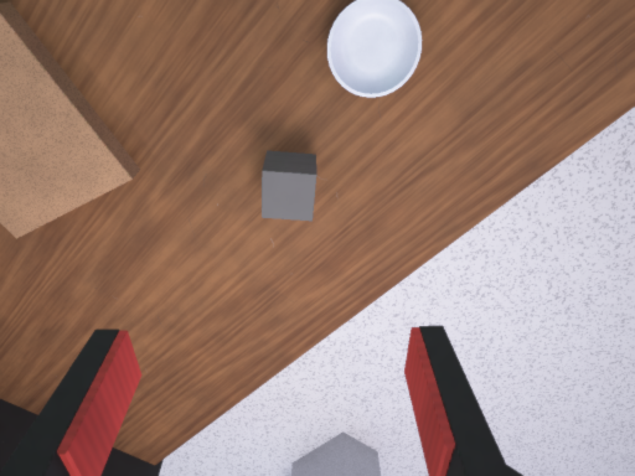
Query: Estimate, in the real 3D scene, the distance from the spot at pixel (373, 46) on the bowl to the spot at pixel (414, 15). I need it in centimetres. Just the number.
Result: 4.1
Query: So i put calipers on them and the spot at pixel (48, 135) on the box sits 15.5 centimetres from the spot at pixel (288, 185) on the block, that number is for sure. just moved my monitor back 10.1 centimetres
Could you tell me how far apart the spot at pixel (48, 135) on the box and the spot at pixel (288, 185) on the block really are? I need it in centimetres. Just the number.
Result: 15.5
